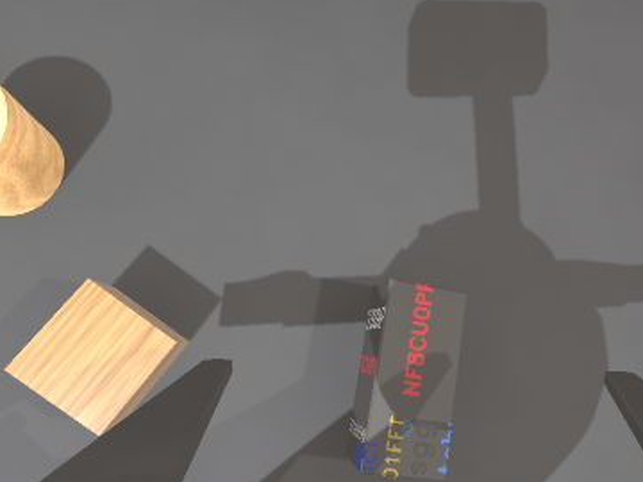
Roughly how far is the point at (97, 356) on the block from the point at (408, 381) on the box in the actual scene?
3.7 inches
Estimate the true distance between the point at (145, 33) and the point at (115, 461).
6.7 inches
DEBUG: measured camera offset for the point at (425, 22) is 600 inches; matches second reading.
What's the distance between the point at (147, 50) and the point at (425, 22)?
4.6 inches
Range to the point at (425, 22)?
I think there's been a mix-up: it looks like 9.5 inches, not 600 inches.
